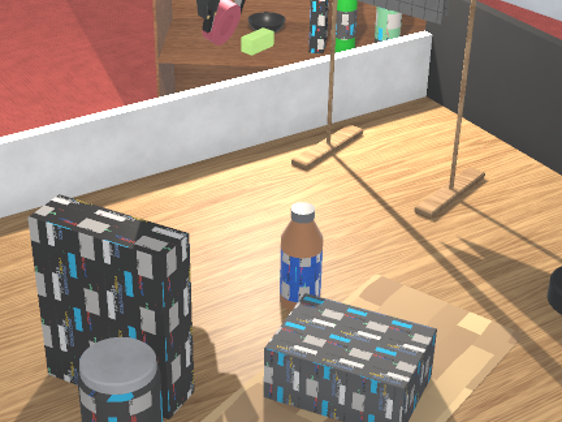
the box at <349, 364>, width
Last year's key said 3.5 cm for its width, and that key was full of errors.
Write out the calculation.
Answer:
Distance: about 126.0 cm
Opposite edges: (271, 338), (425, 386)
Span in pixels = sqrt((425 - 271)^2 + (386 - 338)^2) = 161 px
Focal length: about 1100 px
Real span = distance * span in pixels / focal length = 126.0 * 161 / 1100 = 18.4 cm
